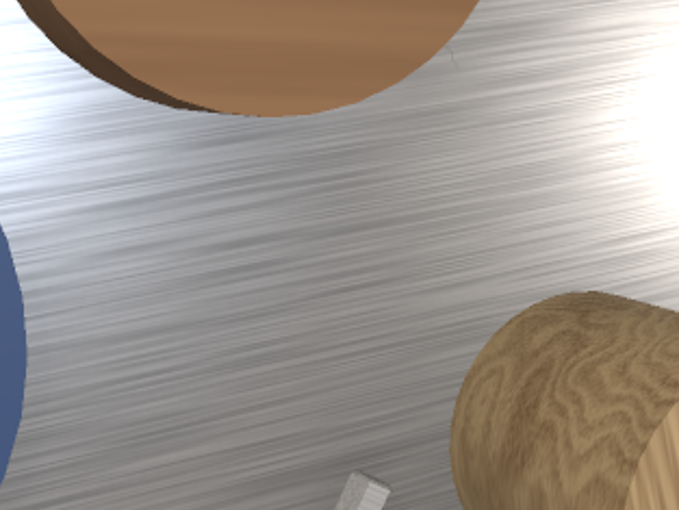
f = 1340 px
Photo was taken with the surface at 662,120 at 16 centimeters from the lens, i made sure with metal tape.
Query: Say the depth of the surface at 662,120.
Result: 16 centimeters.
